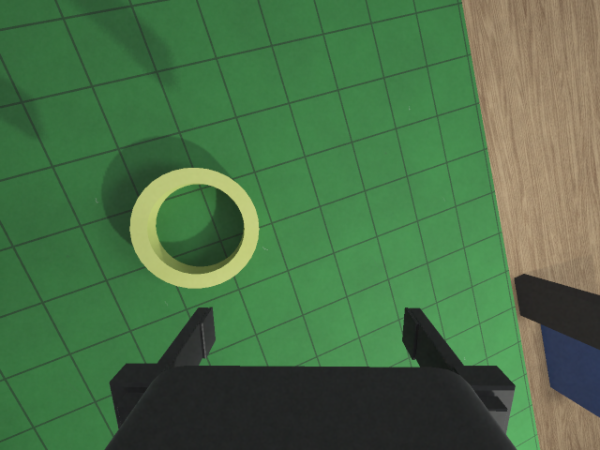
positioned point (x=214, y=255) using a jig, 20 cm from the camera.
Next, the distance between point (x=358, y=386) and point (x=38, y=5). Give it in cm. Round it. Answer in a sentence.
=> I get 25 cm.
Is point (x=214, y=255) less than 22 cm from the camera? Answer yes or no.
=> yes
